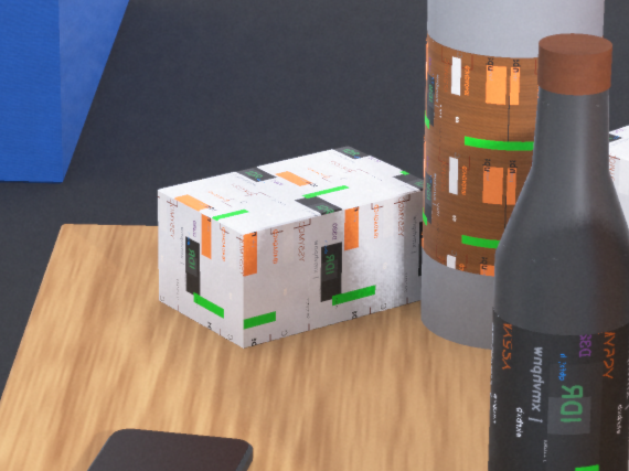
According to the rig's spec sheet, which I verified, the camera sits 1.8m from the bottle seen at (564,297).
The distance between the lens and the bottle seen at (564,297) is 1.8m.
